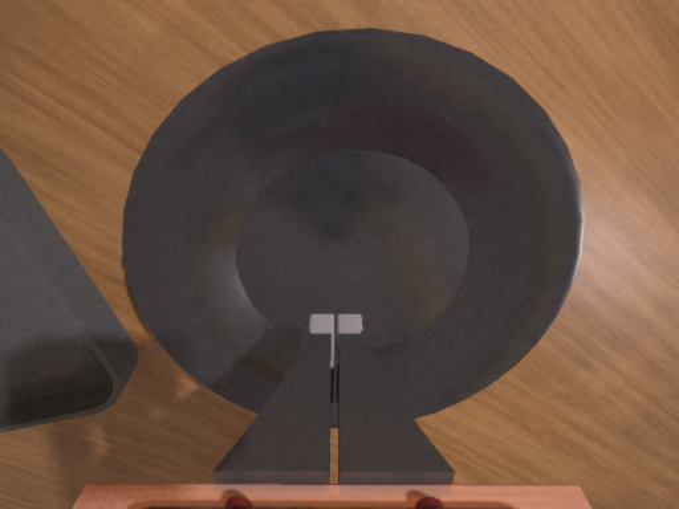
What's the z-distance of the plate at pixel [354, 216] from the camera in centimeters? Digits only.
14.7
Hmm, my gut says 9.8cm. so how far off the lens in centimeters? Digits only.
14.7
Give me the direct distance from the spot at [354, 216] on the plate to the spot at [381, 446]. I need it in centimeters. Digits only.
8.7
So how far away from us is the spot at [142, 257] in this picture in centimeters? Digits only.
13.8
